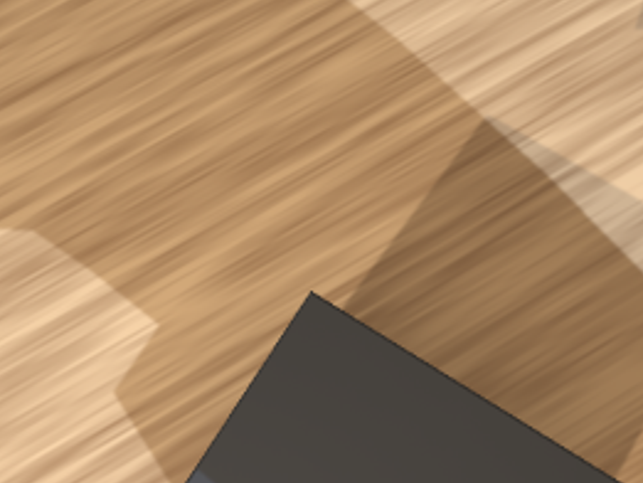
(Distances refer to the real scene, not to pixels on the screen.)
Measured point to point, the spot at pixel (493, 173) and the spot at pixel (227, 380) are 0.098 metres apart.
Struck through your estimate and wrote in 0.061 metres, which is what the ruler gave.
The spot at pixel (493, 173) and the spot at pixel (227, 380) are 0.061 metres apart.
